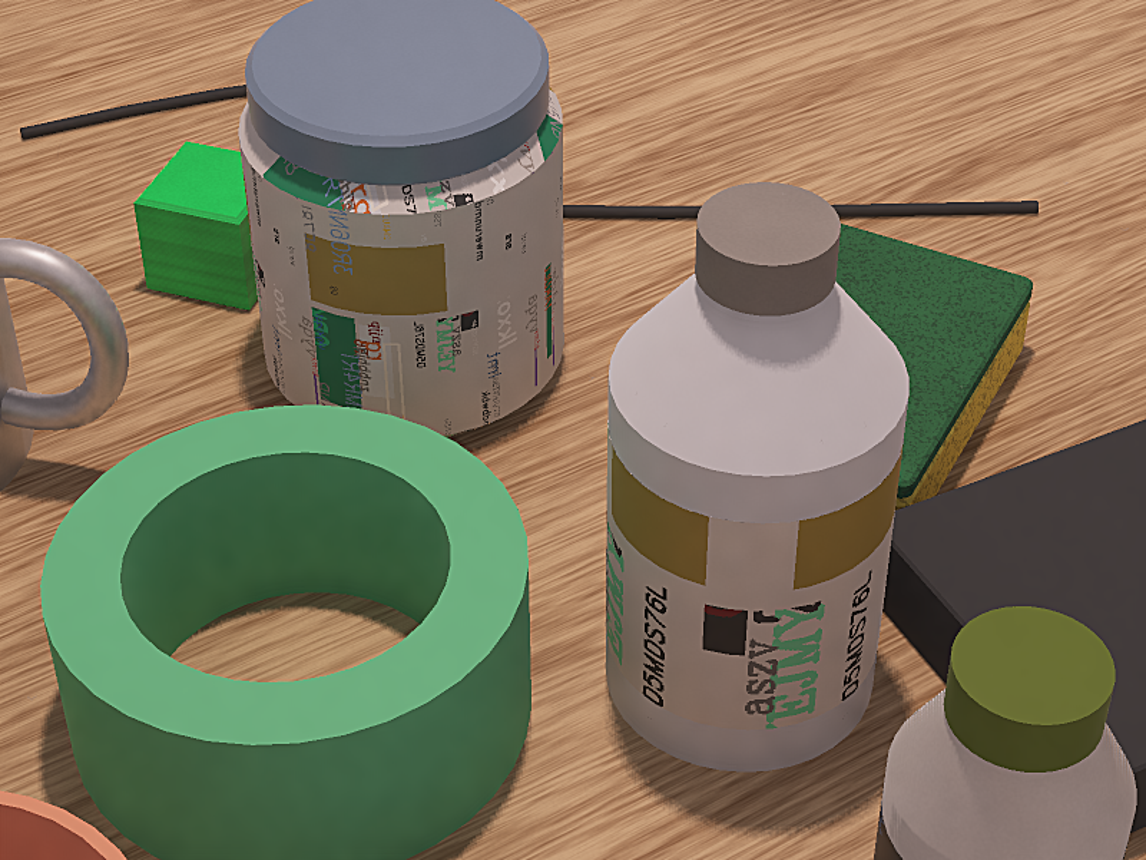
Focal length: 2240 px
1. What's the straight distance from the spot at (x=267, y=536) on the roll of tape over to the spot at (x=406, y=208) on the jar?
roughly 90 mm
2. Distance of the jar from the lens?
roughly 565 mm
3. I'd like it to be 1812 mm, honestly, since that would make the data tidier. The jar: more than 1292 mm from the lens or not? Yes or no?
no
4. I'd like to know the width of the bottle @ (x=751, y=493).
roughly 64 mm
